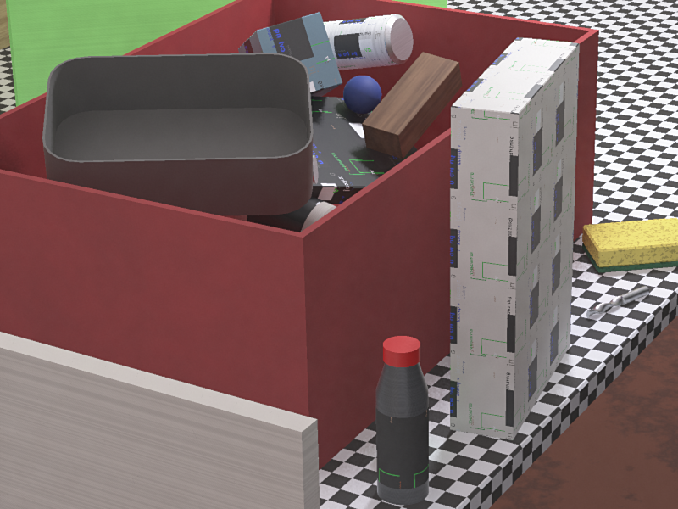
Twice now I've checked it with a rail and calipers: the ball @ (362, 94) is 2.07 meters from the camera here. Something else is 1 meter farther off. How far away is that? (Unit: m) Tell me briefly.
That would be 3.07 meters.

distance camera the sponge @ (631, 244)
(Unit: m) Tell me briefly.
The z-distance from the camera to the sponge @ (631, 244) is 2.07 meters.

